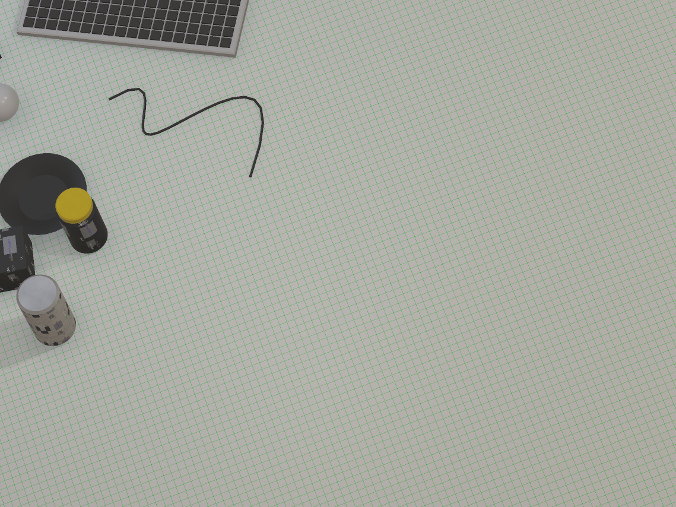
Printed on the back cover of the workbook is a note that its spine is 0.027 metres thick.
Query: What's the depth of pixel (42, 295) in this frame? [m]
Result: approximately 4.91 metres
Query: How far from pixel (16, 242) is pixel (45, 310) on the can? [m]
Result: approximately 0.17 metres
